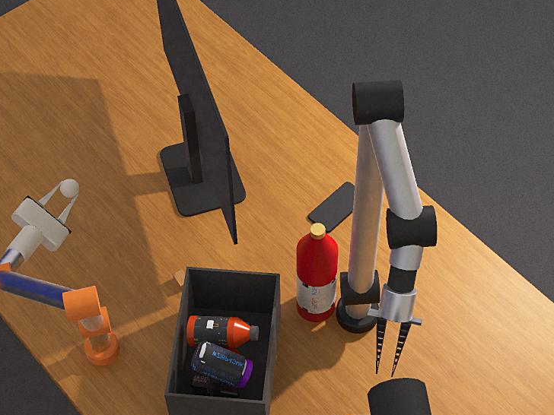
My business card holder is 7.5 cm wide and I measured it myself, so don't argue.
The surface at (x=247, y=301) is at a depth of 238 cm.
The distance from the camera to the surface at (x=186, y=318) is 232 cm.
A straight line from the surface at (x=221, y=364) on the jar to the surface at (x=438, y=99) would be 187 cm long.
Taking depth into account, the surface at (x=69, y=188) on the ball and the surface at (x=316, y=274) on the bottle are 61 cm apart.
